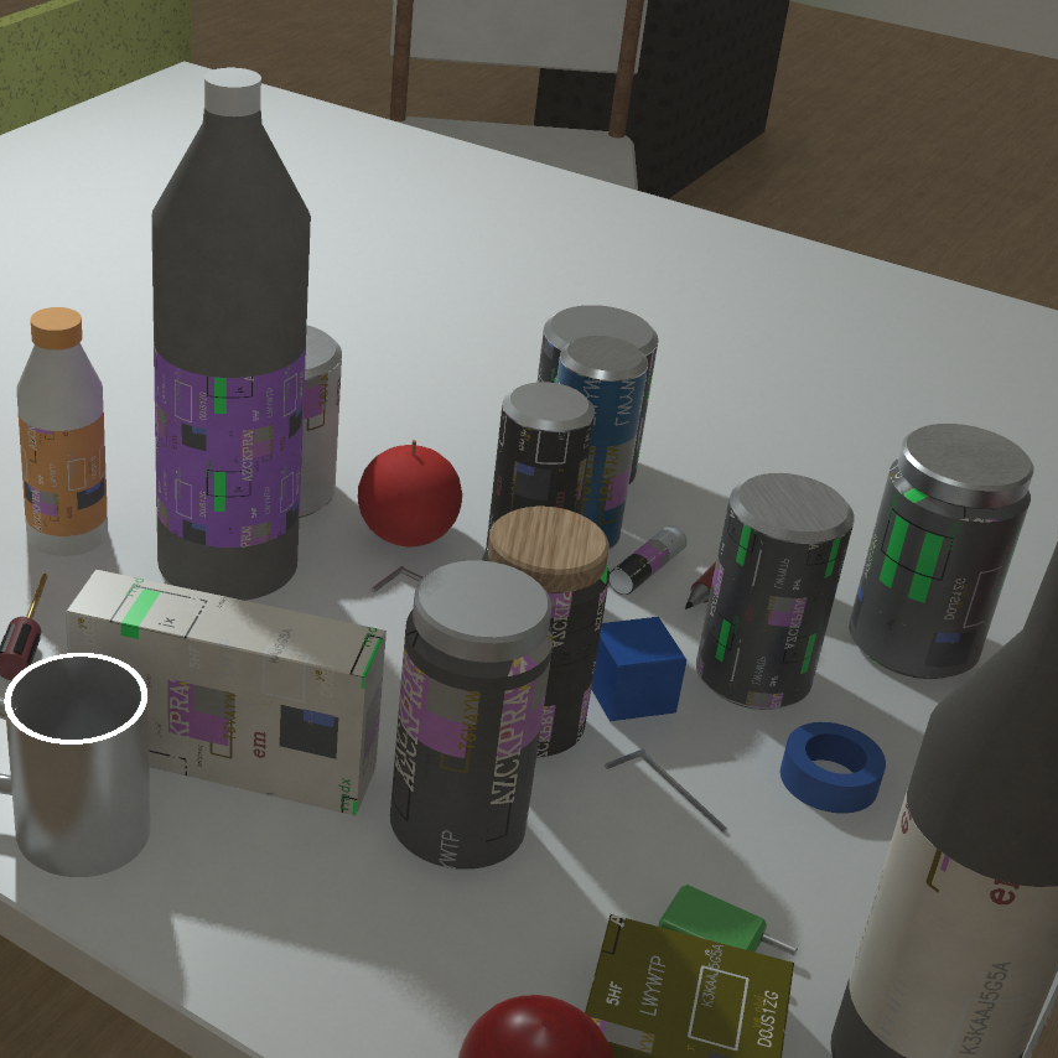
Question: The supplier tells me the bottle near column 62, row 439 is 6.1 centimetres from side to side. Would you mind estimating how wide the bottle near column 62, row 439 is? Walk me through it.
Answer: Physical size = 6.1 cm (given)
There's nothing to calculate: the width is 6.1 cm.
